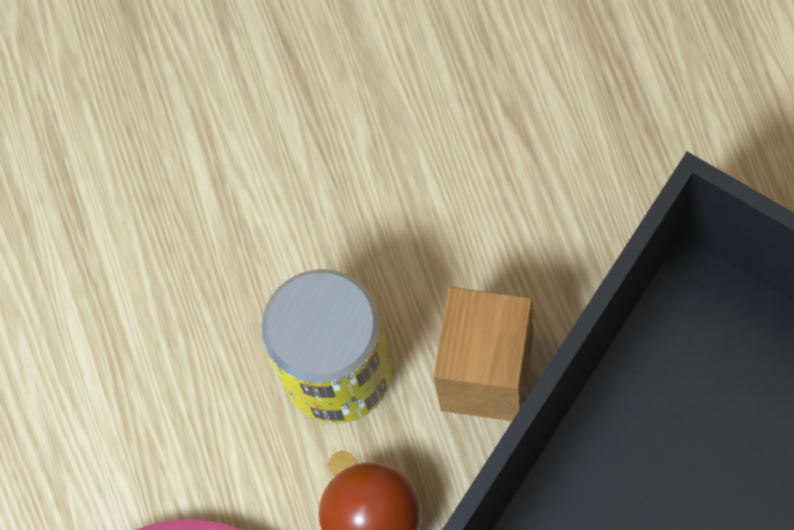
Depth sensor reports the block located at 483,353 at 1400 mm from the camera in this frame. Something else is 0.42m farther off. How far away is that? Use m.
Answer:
1.82m
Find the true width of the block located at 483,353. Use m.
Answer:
about 0.06m
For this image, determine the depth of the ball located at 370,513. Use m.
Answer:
about 1.39m
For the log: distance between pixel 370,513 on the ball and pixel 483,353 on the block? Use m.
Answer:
about 0.14m
